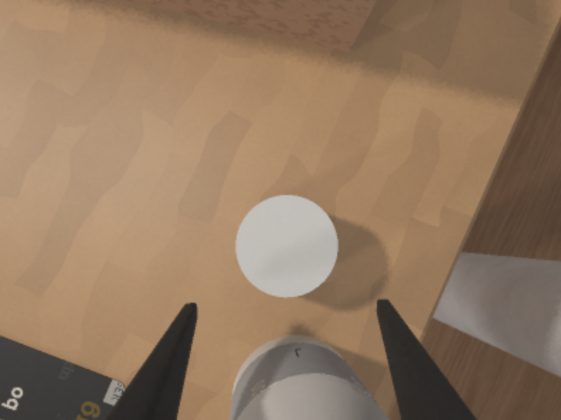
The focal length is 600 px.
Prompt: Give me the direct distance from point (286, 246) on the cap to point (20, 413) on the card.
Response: about 110mm

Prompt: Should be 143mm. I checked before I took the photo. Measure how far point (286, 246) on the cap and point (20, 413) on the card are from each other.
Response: 143mm

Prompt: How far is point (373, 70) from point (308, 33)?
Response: about 38mm

